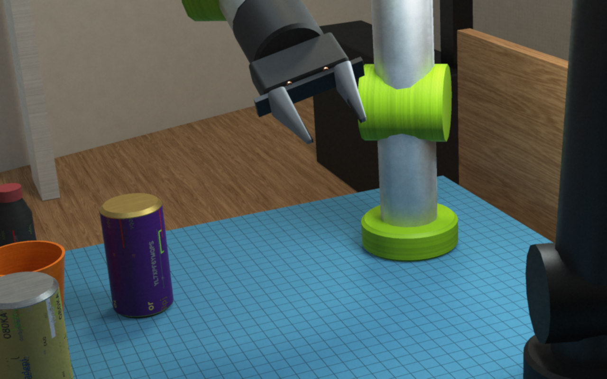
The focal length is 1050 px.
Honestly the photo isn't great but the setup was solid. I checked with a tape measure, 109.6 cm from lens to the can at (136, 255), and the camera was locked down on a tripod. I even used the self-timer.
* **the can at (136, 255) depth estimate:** 109.6 cm
